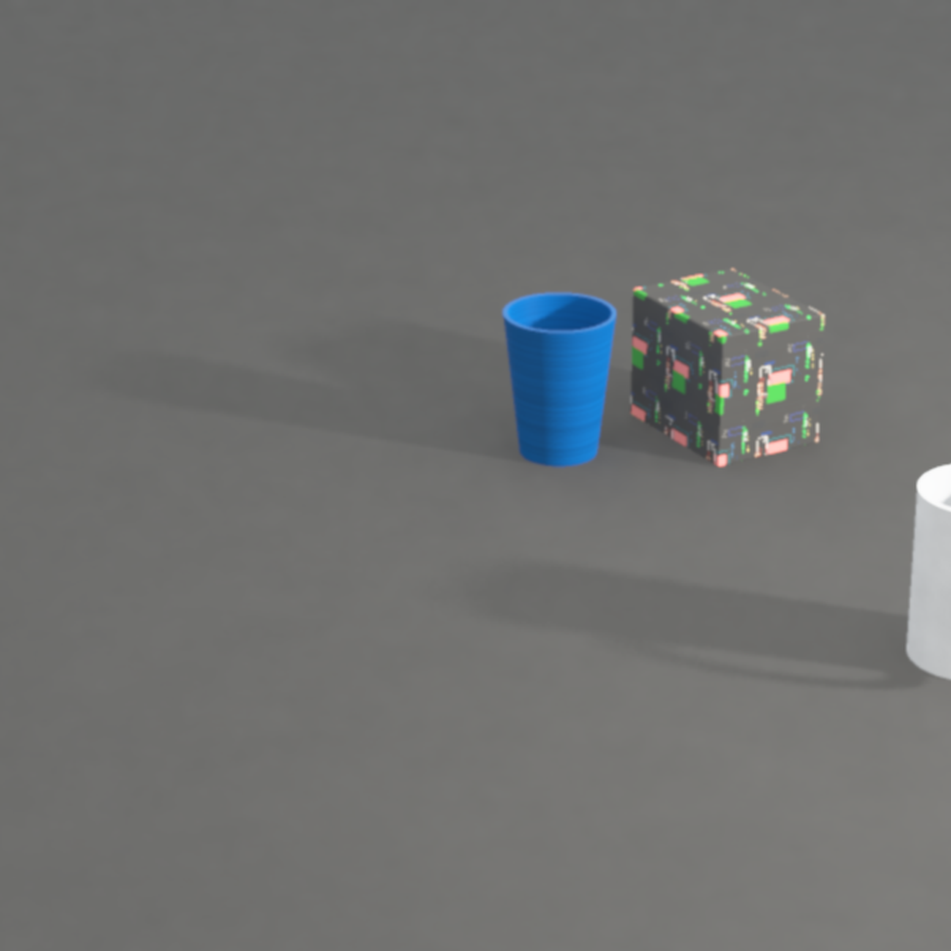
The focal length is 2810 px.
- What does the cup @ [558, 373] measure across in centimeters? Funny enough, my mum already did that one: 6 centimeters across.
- 6 centimeters
